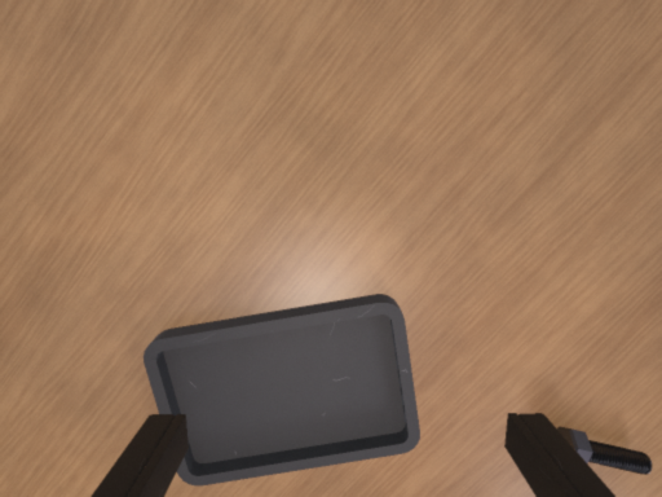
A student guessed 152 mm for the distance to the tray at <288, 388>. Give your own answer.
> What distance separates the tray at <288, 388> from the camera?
around 184 mm
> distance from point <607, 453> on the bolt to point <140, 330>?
around 219 mm
